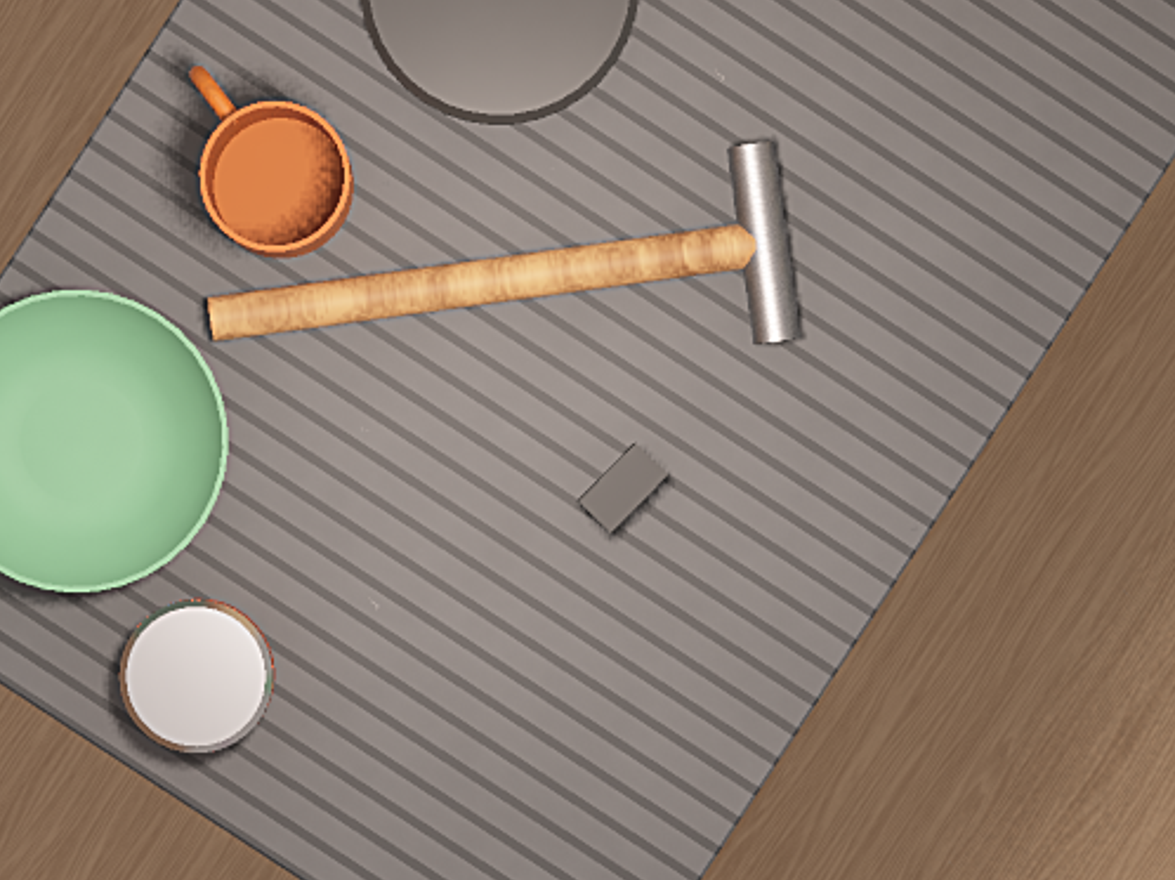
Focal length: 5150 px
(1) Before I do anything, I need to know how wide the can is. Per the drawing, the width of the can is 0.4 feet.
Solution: 0.4 feet
